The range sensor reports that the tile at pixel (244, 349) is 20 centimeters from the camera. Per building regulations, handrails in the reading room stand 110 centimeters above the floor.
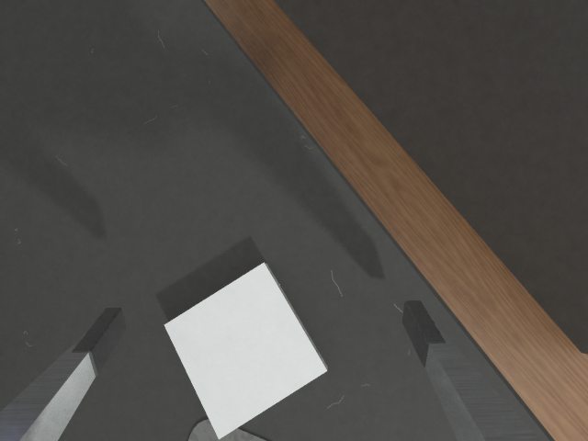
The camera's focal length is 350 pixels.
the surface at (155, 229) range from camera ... 23.5 centimeters
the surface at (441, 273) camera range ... 126 centimeters
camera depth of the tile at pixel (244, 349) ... 20 centimeters
